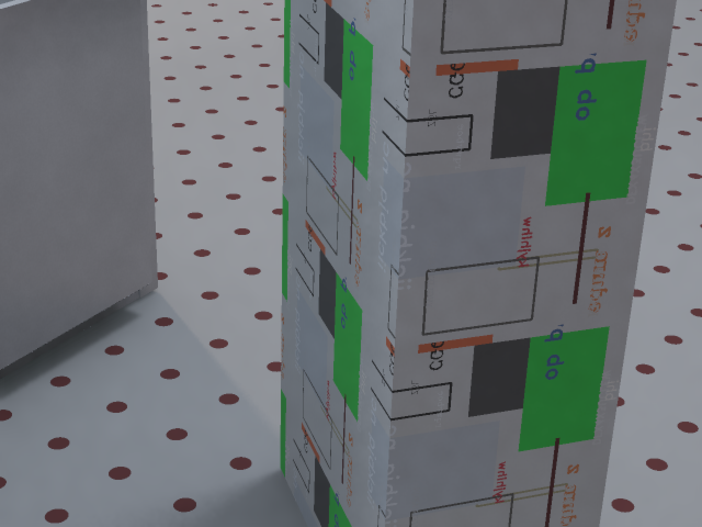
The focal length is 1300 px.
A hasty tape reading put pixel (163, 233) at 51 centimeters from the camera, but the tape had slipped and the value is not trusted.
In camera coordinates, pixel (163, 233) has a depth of 57.6 centimeters.
